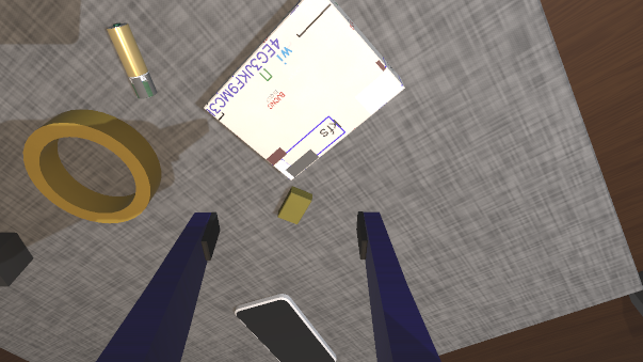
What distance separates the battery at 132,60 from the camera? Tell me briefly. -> Looks like 25.8 centimetres.
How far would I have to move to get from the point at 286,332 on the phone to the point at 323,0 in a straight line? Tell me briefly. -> Roughly 37.2 centimetres in a straight line.
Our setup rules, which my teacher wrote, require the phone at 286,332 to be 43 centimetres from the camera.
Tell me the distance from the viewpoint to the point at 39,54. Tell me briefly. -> Depth: 27.1 centimetres.
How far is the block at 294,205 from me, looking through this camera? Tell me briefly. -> The block at 294,205 sits about 33.2 centimetres away.
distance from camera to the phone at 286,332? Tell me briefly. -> Maybe 45 centimetres.
